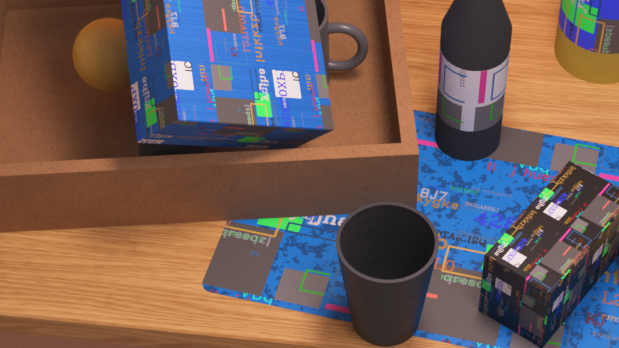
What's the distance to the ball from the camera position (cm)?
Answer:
Maybe 127.1 centimeters.
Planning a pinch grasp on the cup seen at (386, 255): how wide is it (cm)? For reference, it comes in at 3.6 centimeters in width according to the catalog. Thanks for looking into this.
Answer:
No need to estimate: it's 3.6 centimeters.
